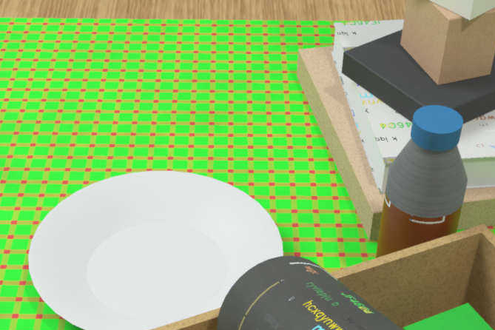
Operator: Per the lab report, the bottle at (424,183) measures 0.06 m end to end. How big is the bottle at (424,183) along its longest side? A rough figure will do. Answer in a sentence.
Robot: It's 0.06 m long.
